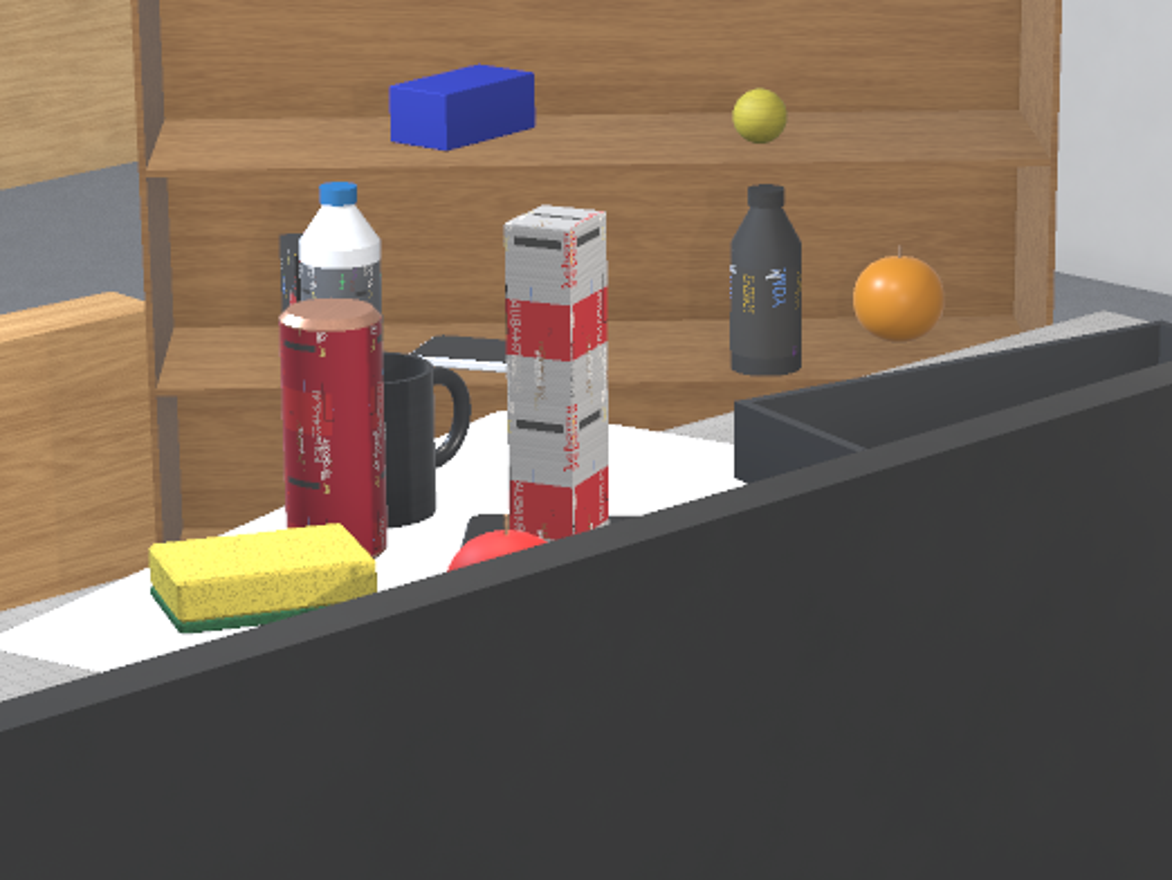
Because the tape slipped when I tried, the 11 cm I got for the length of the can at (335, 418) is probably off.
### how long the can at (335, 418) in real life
12 cm

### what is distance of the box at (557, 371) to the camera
194 cm

